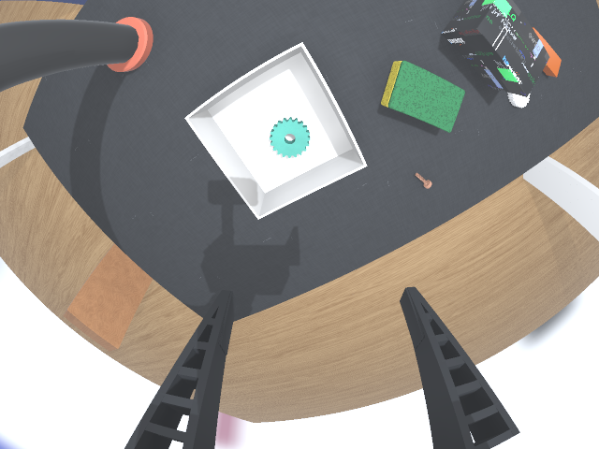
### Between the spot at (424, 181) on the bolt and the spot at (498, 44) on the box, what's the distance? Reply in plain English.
I get 25.1 cm.

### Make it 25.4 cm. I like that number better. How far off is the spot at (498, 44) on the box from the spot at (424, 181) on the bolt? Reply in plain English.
About 25.1 cm, straight-line.

